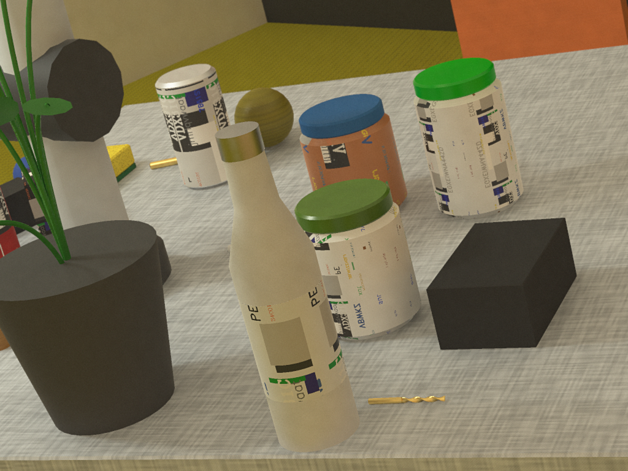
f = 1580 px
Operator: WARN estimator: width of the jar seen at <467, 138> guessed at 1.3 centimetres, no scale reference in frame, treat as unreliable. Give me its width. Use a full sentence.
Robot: The jar seen at <467, 138> measures 7.9 centimetres across.
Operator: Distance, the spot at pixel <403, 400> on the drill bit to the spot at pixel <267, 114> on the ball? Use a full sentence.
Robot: From the spot at pixel <403, 400> on the drill bit to the spot at pixel <267, 114> on the ball it is 66 centimetres.
